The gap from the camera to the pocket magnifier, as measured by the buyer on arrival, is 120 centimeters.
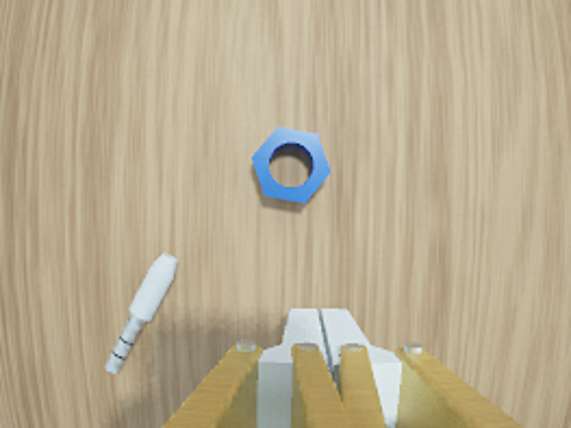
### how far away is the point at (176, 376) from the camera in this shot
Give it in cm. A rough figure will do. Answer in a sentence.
The point at (176, 376) sits about 18 centimeters away.

